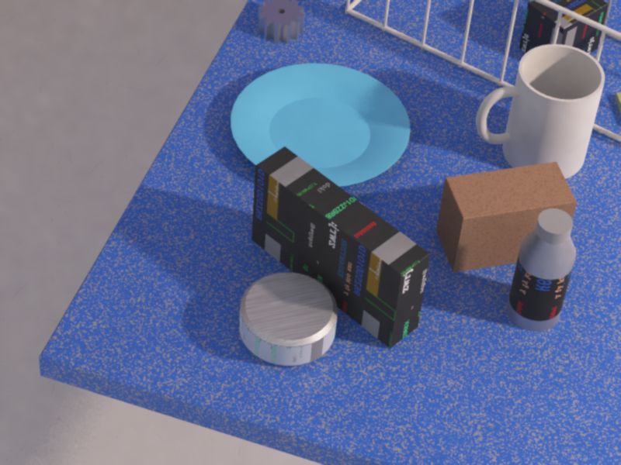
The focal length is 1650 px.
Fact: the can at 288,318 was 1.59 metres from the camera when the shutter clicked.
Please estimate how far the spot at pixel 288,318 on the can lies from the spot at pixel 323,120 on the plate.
About 0.32 metres.
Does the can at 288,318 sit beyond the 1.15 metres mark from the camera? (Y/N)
Y.
